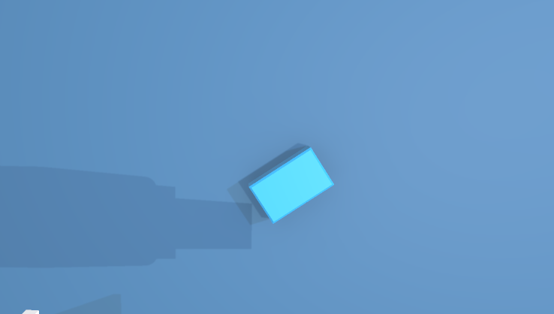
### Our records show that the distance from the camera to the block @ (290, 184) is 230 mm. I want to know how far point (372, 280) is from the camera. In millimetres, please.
252

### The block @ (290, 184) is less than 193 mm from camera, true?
No

